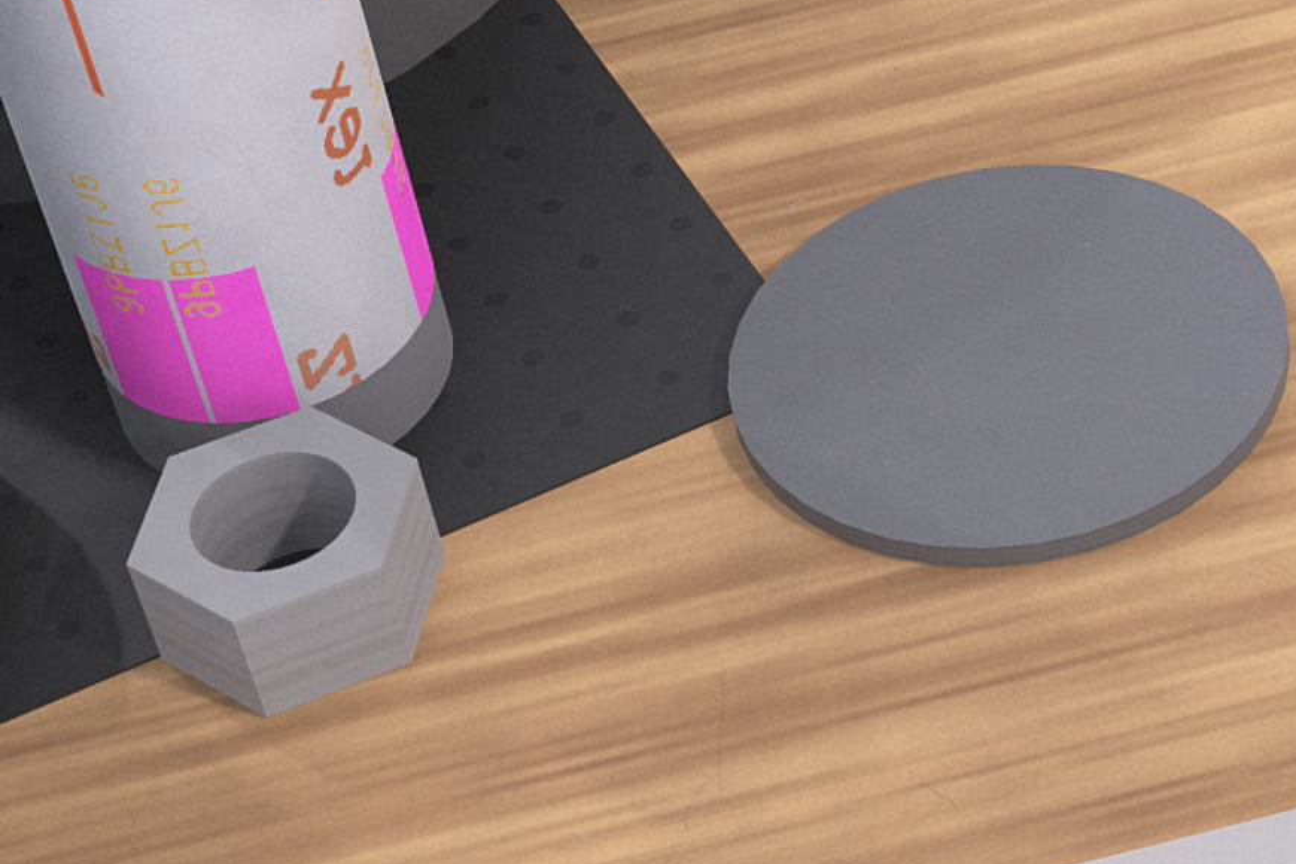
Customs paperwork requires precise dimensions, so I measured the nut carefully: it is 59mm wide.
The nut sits 785mm from the camera.
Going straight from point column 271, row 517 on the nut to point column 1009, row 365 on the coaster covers 153mm.
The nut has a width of 59mm.
